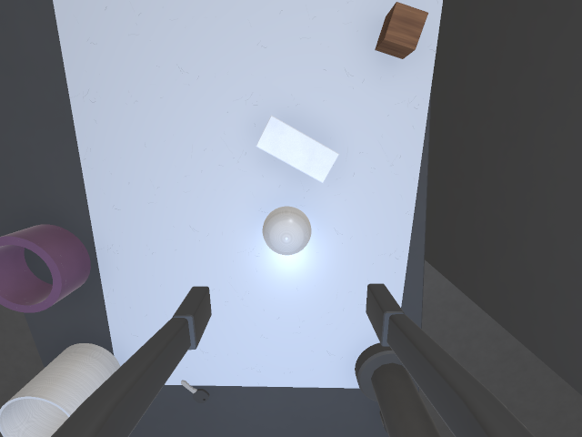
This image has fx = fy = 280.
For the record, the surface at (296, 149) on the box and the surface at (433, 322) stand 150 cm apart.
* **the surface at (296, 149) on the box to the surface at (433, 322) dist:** 150 cm
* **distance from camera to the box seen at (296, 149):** 31.5 cm
